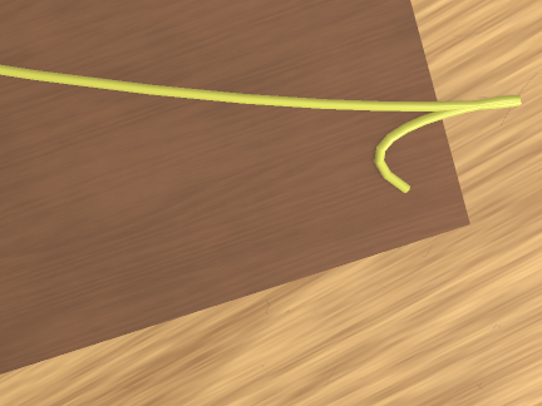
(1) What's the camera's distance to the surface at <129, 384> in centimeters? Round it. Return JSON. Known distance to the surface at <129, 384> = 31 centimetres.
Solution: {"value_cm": 31}
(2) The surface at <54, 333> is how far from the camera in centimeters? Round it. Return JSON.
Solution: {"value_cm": 30}
